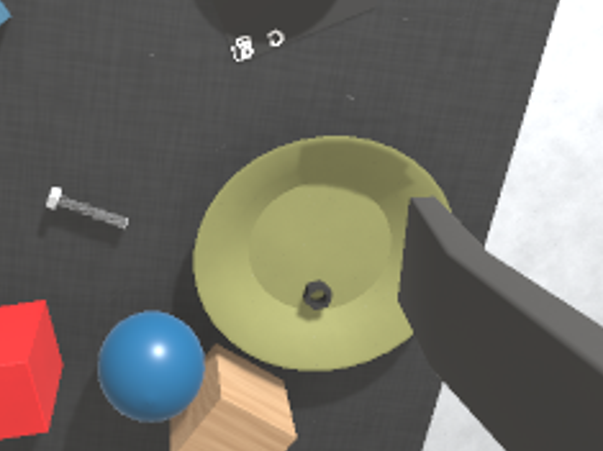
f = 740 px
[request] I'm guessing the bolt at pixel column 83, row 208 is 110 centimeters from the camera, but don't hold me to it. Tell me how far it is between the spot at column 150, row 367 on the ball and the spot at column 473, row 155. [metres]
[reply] 0.234 m
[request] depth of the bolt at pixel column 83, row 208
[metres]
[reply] 0.432 m
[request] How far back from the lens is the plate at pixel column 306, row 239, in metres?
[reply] 0.471 m
